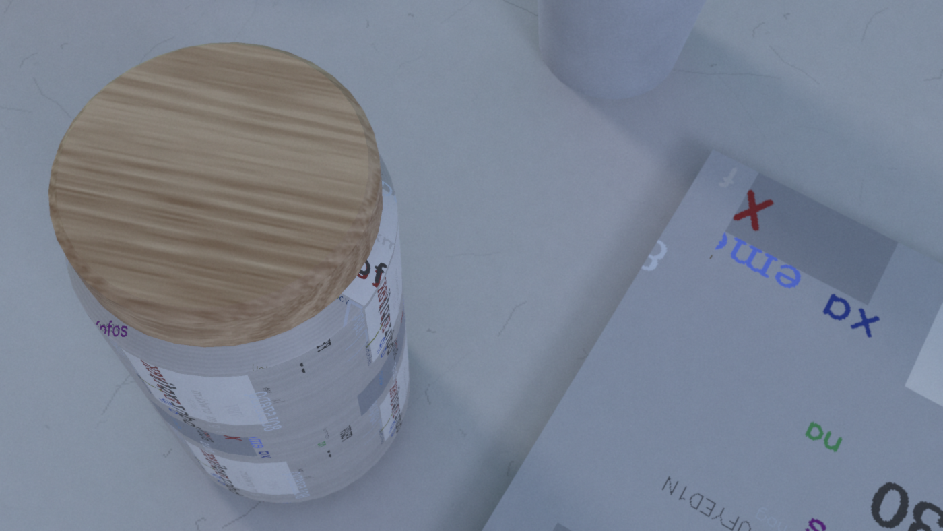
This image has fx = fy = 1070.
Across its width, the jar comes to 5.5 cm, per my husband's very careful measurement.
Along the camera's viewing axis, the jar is 17 cm out.
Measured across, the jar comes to 5.5 cm.
